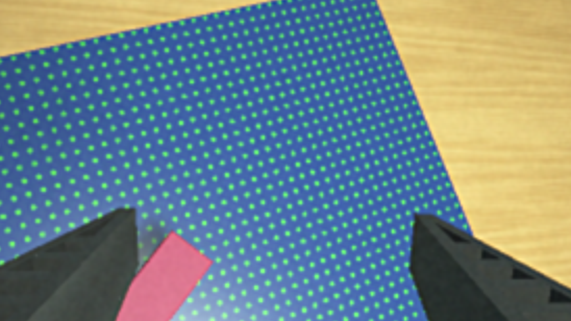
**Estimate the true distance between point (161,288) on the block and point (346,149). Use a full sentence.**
The distance from point (161,288) on the block to point (346,149) is 22.6 cm.

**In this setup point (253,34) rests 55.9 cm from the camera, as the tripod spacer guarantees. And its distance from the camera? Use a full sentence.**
Point (253,34) sits 55.9 cm from the camera.

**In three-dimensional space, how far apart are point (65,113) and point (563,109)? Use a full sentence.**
Going straight from point (65,113) to point (563,109) covers 52.7 cm.

